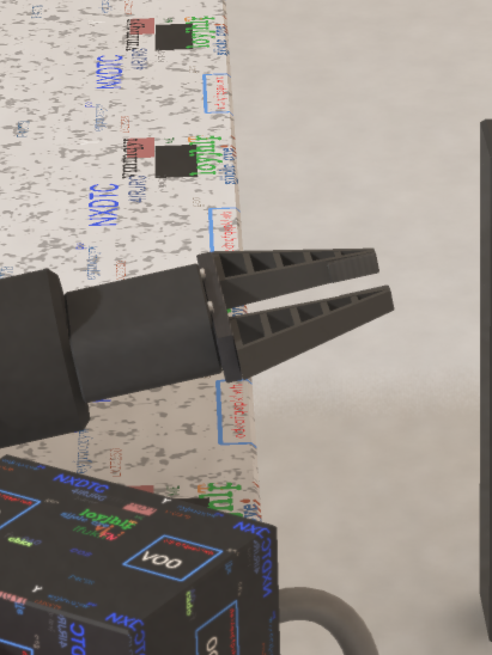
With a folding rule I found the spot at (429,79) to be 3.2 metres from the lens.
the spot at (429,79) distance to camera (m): 3.2
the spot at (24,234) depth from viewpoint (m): 1.189
